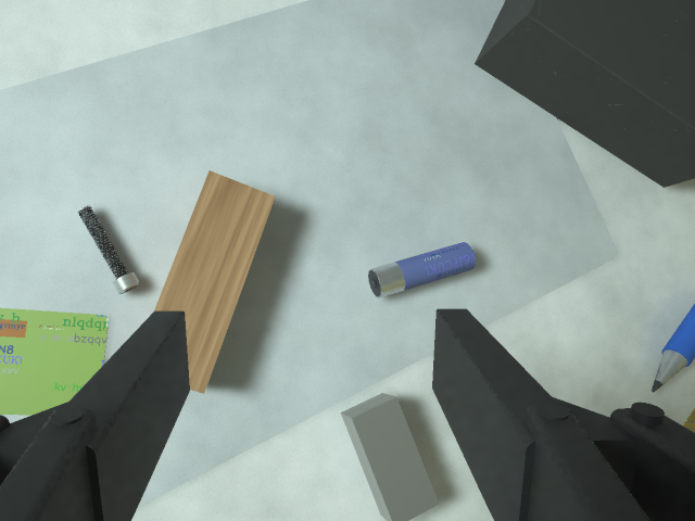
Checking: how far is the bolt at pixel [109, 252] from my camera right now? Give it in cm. 28.5 centimeters
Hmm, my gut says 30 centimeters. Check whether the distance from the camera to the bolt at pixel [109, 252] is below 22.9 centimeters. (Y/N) N
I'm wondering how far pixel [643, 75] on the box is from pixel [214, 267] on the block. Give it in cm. 28 centimeters
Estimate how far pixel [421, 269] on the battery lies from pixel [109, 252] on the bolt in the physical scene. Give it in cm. 17.8 centimeters
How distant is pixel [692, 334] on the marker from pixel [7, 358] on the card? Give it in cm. 42.4 centimeters
